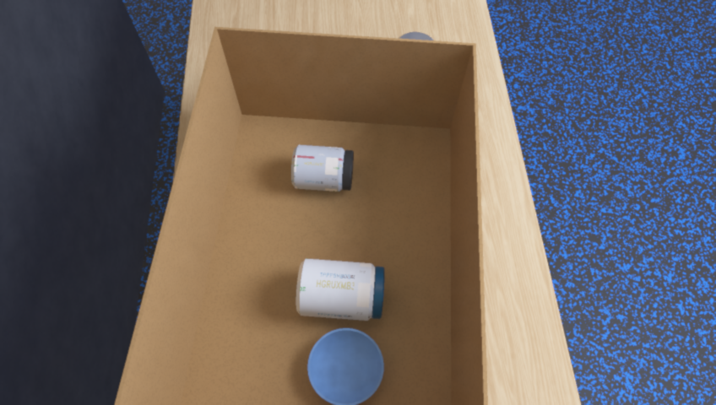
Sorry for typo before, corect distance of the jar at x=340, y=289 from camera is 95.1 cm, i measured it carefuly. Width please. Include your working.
Distance ≈ 95.1 cm (given)
Edges: (338, 317), (342, 262)
Apparent size = √((342 − 338)² + (317 − 262)²) = 55 px
Focal length ≈ 550 px
True size = distance × apparent size / focal length = 95.1 × 55 / 550 = 9.5 cm
